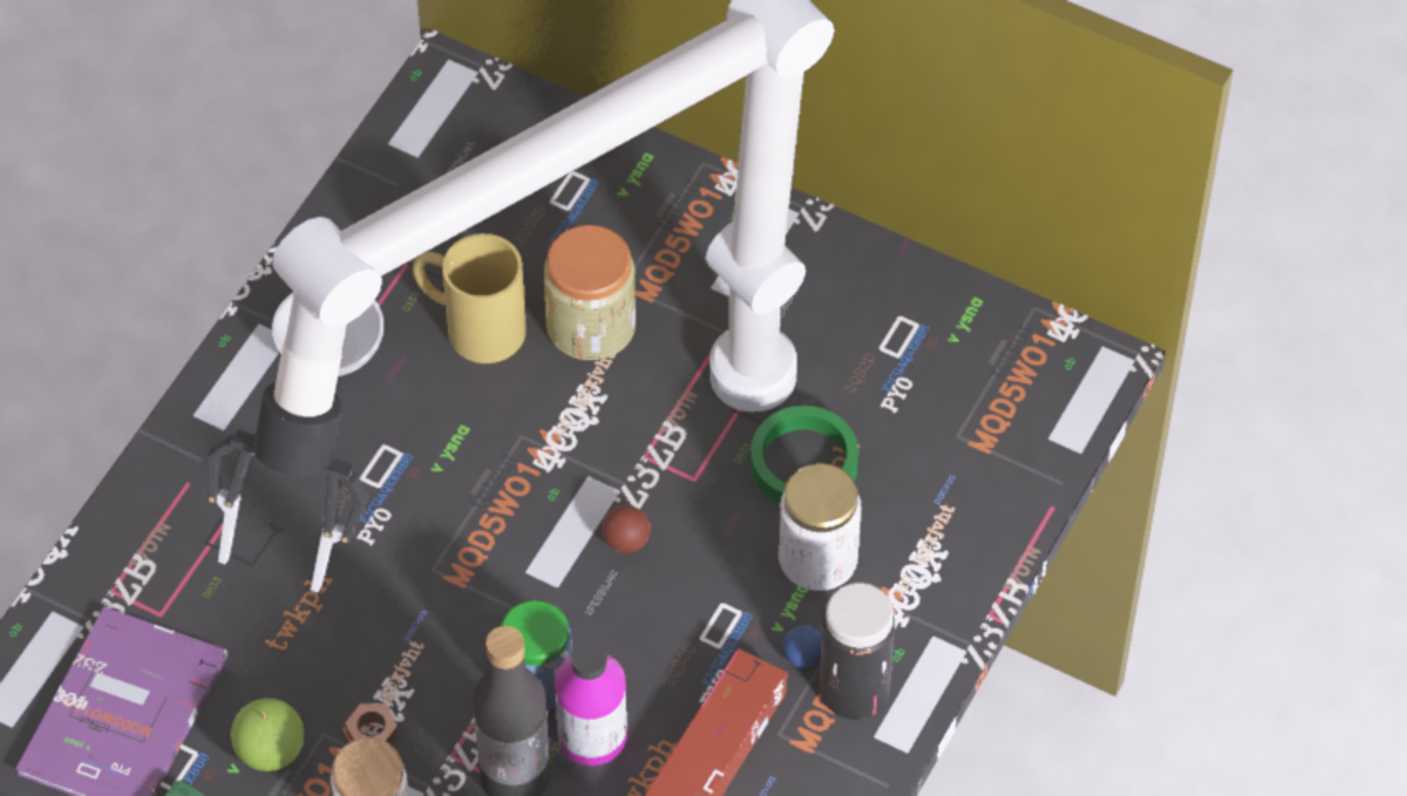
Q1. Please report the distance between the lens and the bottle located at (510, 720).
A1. 347 centimetres.

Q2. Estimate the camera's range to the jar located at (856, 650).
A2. 353 centimetres.

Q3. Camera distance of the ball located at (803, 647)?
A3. 363 centimetres.

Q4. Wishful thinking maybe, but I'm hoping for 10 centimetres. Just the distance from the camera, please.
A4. 363 centimetres.

